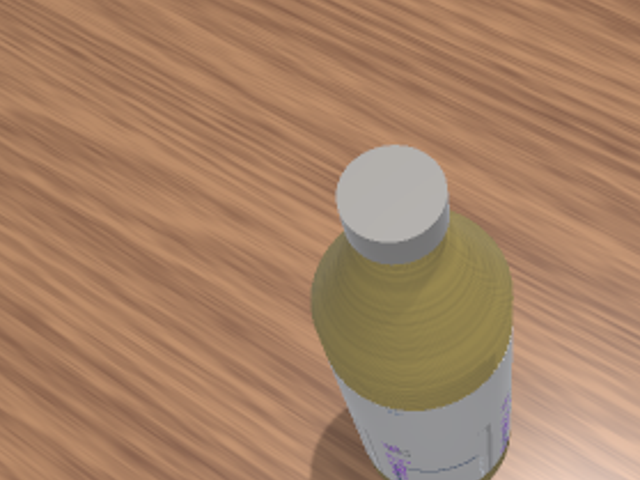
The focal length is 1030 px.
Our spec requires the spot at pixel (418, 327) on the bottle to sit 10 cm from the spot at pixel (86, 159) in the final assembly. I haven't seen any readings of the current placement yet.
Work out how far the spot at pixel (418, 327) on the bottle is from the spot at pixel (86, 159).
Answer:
Approx. 30.9 cm
